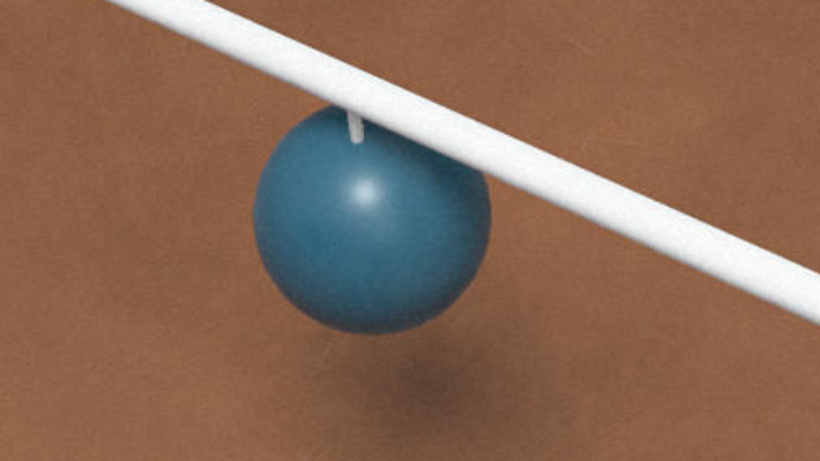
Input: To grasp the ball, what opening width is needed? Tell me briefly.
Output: About 5.4 centimeters across.
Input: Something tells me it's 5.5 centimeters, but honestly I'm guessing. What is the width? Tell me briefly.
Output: It's about 5.4 centimeters across.
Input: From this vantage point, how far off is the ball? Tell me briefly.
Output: Close to 48.8 centimeters.
